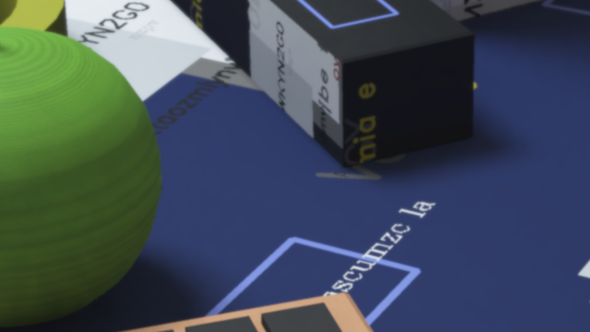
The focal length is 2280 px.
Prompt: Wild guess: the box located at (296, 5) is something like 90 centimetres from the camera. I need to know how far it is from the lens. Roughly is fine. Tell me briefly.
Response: Somewhere near 67 centimetres.

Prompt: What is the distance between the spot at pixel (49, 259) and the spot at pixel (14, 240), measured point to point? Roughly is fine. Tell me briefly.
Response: 1 centimetre or so.

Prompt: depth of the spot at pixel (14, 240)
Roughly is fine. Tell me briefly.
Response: About 54 centimetres.

